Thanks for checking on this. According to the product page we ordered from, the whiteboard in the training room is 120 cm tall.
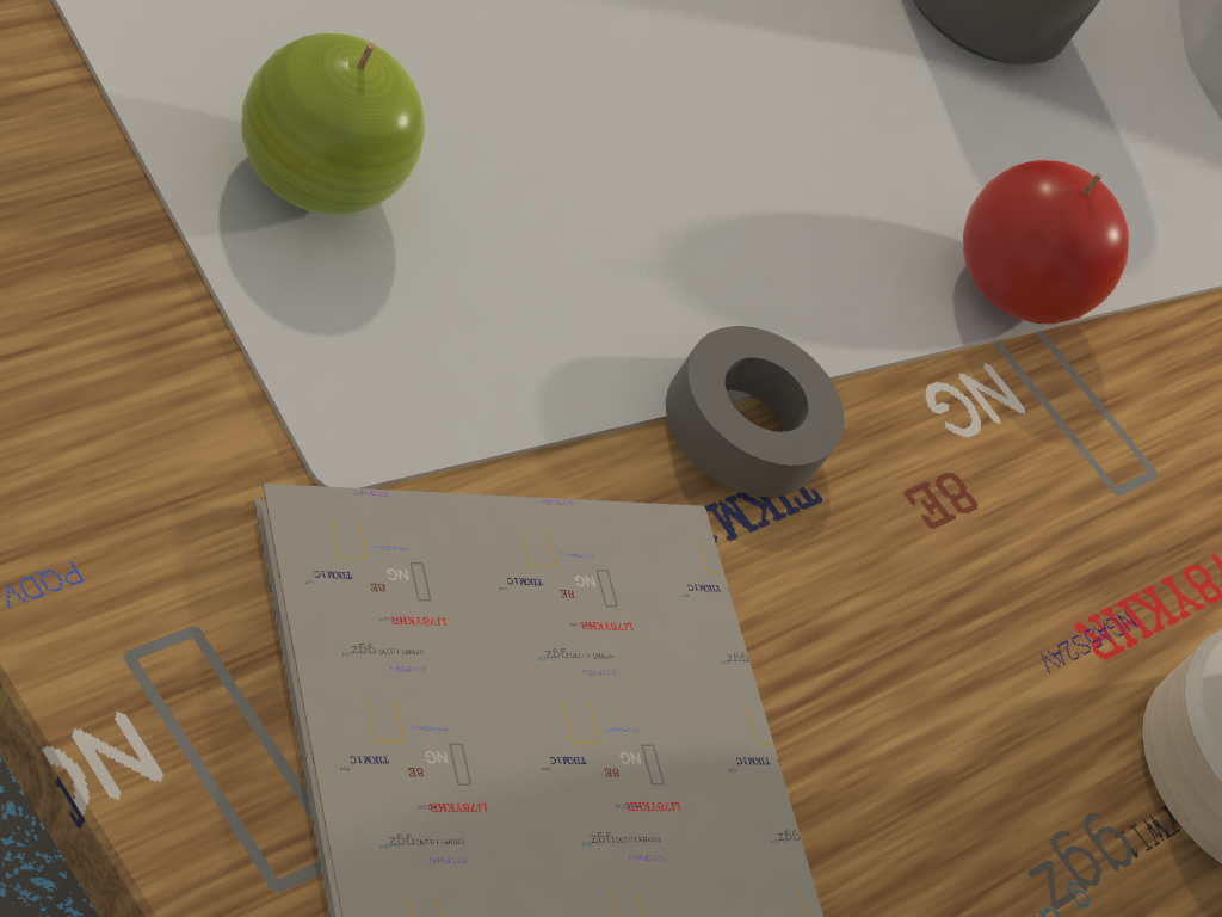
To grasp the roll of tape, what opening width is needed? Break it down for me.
Depth ~ 92.8 cm
Endpoints: (685, 359), (822, 462)
Span in pixels = sqrt((822 - 685)**2 + (462 - 359)**2) = 171 px
Focal length ~ 2700 px
True span = depth * span in pixels / focal length = 92.8 * 171 / 2700 = 5.9 cm
